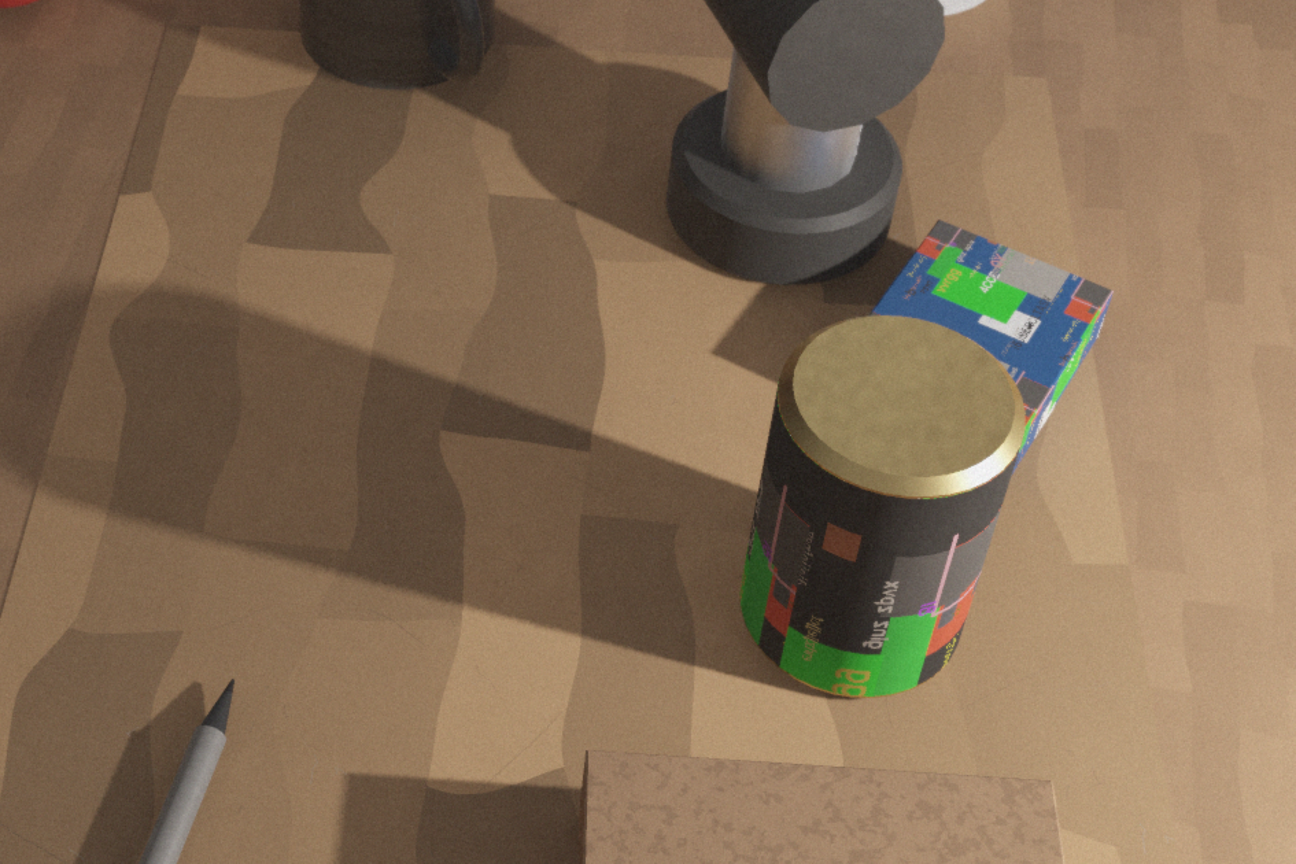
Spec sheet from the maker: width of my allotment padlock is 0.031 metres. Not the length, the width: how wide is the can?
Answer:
around 0.071 metres
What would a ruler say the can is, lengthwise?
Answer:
around 0.125 metres
